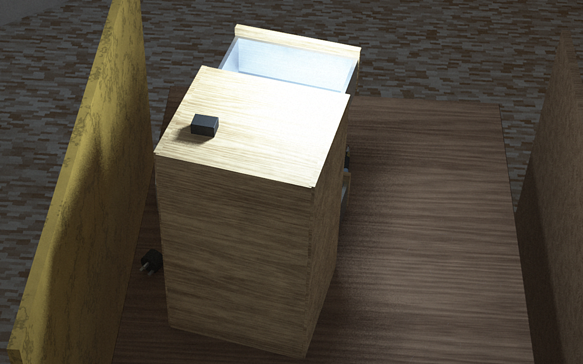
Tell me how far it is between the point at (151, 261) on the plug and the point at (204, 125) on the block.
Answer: 0.49 metres
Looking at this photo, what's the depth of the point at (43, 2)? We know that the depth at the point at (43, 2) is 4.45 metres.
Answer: 4.45 metres
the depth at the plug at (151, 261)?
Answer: 2.23 metres
